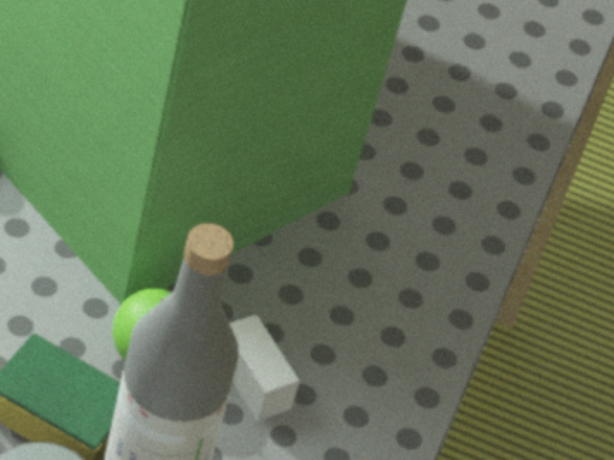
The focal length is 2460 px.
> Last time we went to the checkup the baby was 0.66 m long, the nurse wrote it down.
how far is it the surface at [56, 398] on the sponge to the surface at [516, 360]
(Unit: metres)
1.18 m
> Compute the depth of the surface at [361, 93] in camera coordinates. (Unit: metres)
1.96 m
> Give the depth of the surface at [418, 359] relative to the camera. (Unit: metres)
1.97 m
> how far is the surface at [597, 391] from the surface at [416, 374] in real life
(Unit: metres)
1 m
